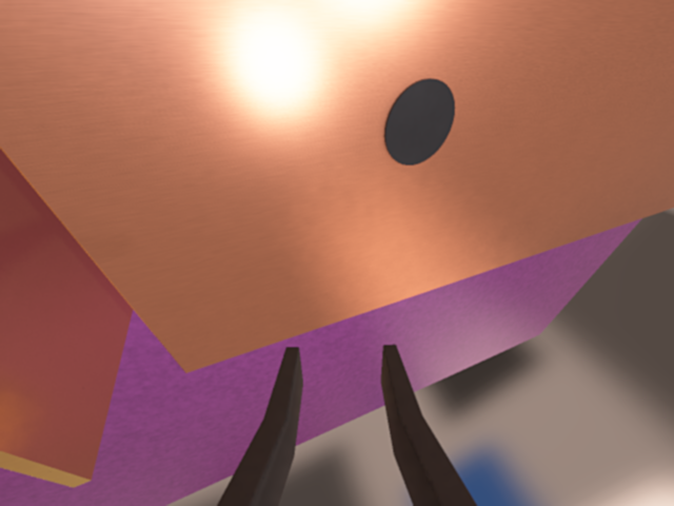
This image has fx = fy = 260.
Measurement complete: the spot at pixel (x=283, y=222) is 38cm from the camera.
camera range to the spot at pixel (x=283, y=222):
38cm
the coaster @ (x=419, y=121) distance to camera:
36cm
